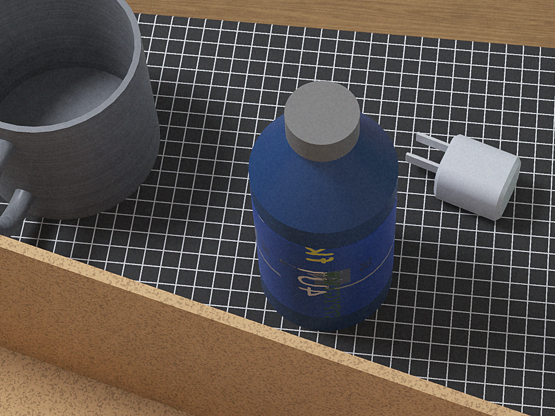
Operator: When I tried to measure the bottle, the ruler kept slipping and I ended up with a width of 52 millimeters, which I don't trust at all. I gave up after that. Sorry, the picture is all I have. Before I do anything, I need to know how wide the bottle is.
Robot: 61 millimeters
